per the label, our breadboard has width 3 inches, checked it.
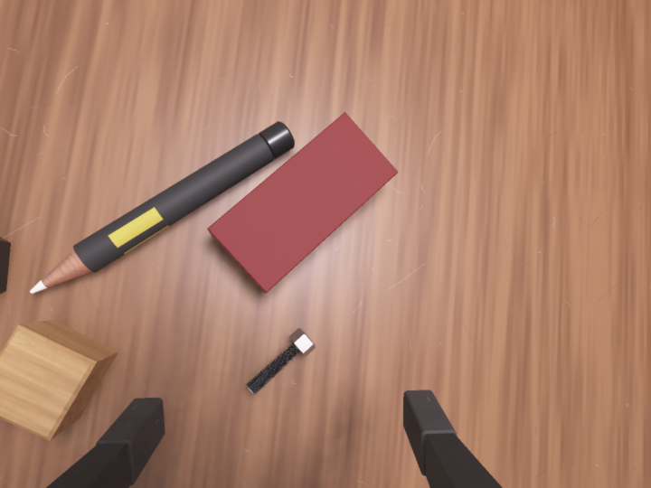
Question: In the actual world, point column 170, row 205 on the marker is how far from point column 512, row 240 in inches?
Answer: 6

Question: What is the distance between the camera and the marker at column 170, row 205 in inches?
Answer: 6.5

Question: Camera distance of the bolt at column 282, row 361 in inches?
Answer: 6.8

